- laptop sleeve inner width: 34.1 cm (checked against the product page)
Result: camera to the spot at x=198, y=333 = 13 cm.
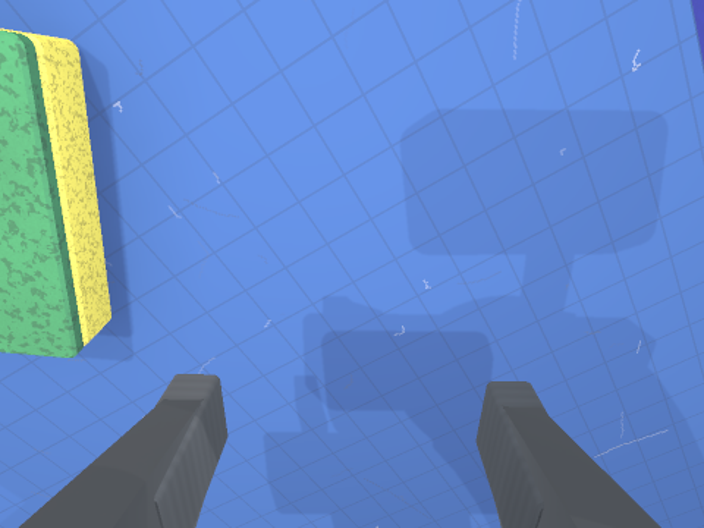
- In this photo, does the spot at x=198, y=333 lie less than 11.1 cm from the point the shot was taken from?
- no
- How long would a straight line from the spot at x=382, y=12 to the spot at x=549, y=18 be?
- about 4 cm
